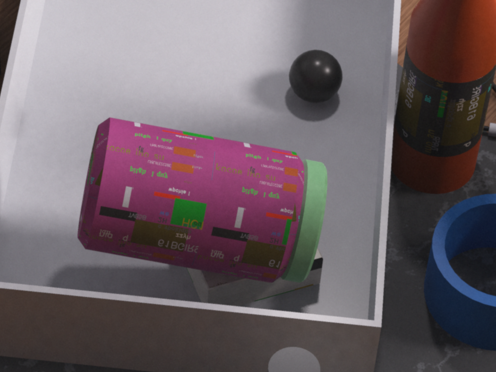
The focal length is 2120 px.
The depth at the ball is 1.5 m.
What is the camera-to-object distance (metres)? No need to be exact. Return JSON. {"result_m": 1.5}
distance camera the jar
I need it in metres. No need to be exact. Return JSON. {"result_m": 1.3}
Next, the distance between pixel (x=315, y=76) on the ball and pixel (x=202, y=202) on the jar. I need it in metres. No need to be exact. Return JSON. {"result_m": 0.2}
